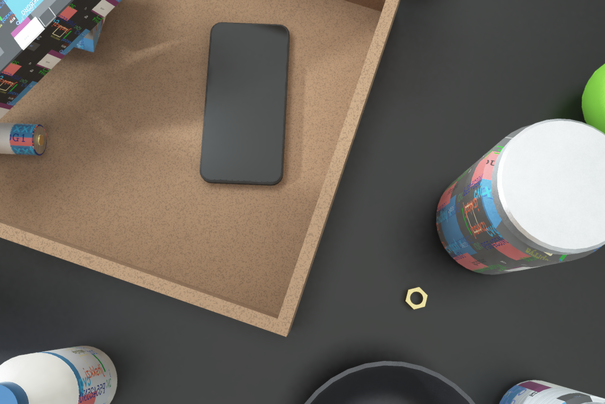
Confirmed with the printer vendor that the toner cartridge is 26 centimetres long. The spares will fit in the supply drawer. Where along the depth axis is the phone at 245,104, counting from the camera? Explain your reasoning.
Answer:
Real size ≈ 6.9 cm
Edges: (205, 101), (286, 105)
Apparent size = √((286 − 205)² + (105 − 101)²) = 81 px
Focal length ≈ 570 px
Distance from the camera = focal length × real size ÷ apparent size = 570 × 6.9 ÷ 81 = 48.6 cm
